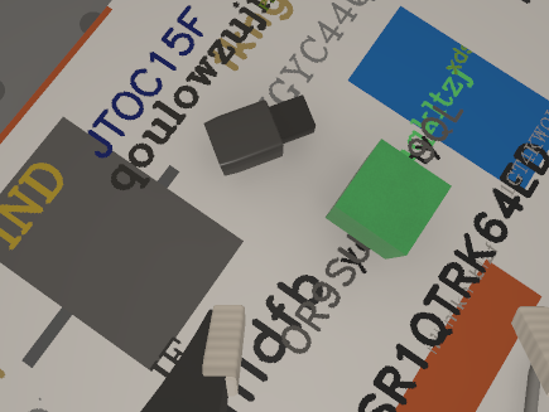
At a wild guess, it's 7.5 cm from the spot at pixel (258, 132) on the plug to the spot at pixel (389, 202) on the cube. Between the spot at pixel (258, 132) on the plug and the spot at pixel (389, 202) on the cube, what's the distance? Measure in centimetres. 5.9
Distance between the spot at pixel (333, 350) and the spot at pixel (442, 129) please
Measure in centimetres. 11
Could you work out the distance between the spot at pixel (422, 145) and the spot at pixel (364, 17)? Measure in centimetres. 6.7
